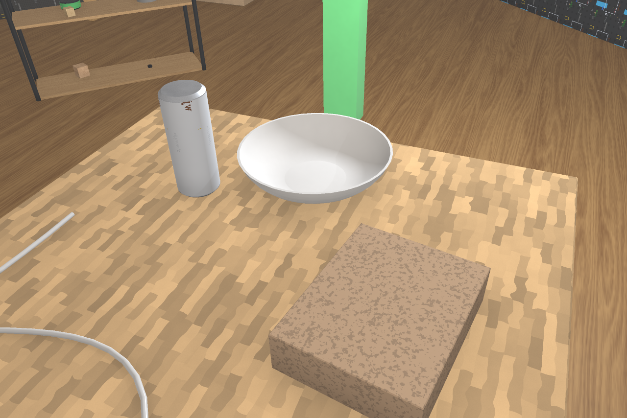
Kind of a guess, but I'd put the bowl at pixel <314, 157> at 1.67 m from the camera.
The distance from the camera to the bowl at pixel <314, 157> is 0.71 m.
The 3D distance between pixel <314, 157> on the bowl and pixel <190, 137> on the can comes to 0.18 m.
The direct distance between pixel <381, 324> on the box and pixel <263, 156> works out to 0.33 m.
